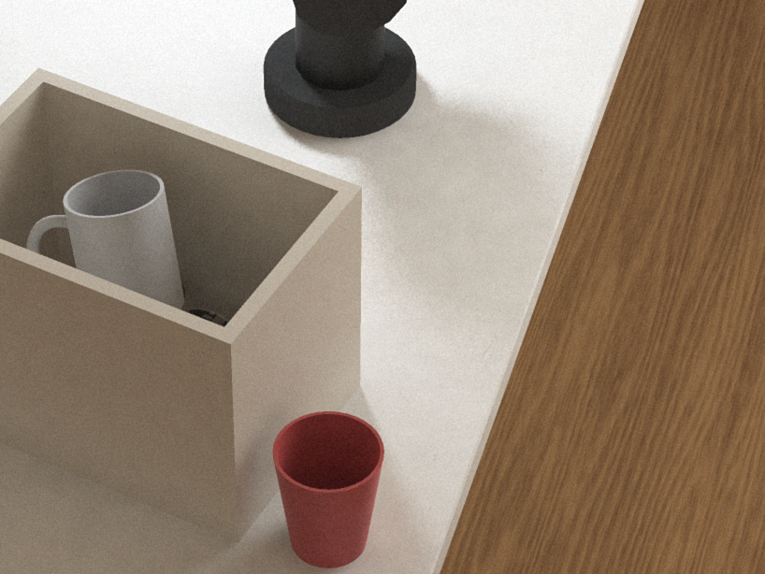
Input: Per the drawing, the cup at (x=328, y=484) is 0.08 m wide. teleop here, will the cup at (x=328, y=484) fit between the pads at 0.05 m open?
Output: No
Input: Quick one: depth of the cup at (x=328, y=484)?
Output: 2.39 m
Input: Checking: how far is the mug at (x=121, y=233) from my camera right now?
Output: 2.34 m
